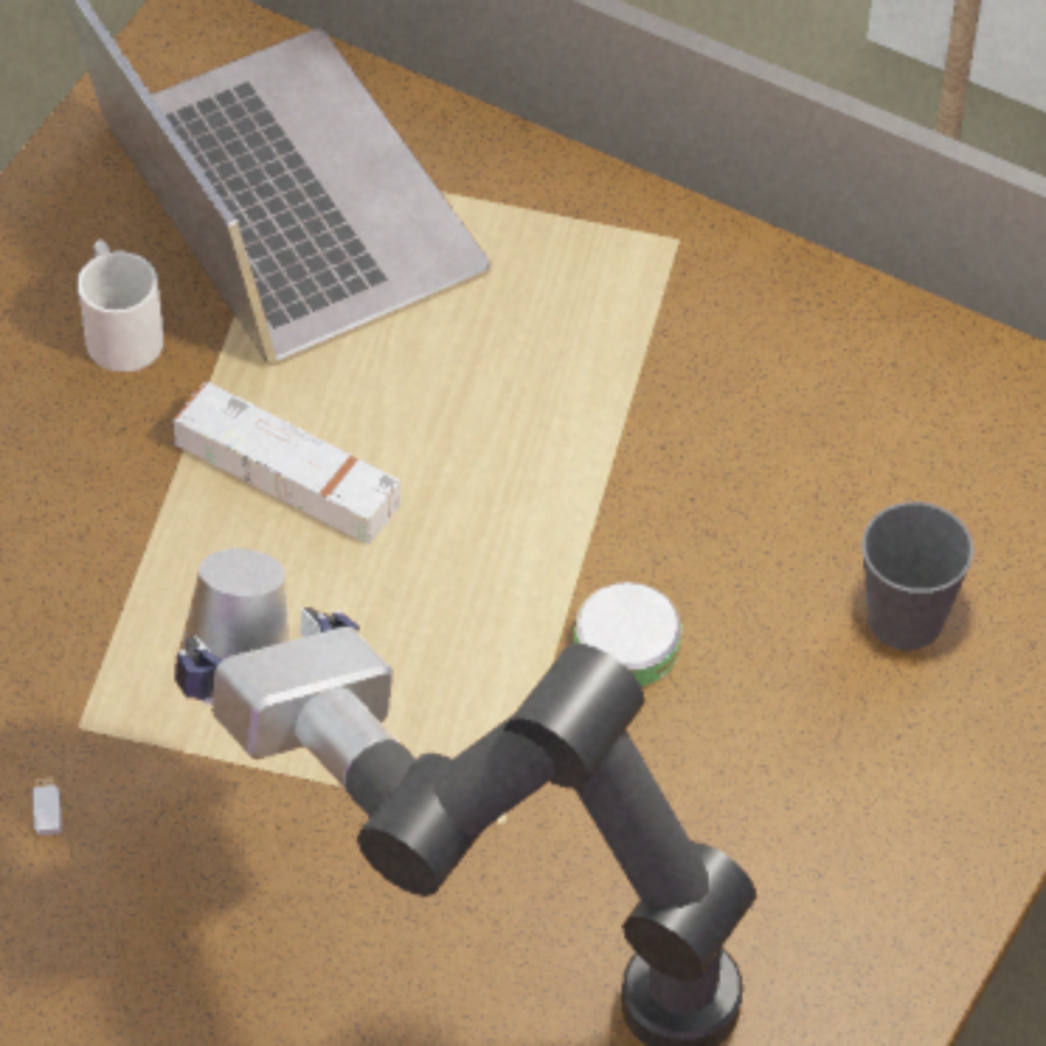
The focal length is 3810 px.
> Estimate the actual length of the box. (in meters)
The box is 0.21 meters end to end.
0.21 m
